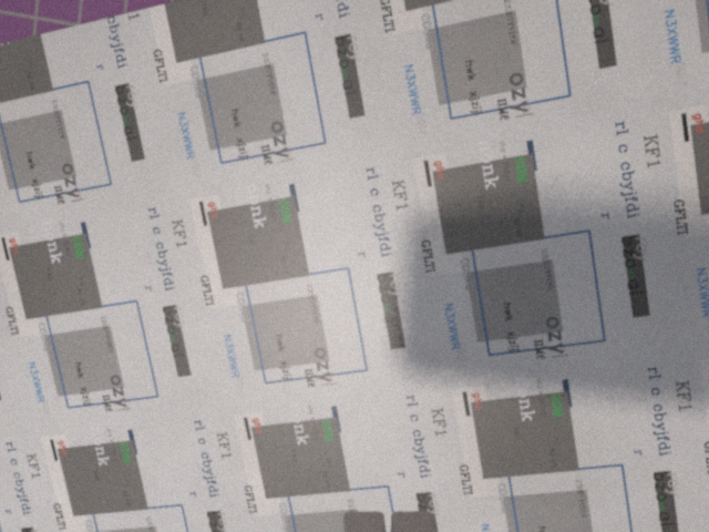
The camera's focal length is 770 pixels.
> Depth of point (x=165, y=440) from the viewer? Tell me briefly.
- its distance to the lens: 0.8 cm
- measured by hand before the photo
About 20.8 cm, going by the photo. Is 0.8 cm a typo?
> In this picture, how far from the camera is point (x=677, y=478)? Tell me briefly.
That's 18.7 cm.
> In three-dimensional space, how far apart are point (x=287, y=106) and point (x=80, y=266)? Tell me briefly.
Just about 7.1 cm.
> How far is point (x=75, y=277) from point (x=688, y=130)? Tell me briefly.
About 15.7 cm apart.
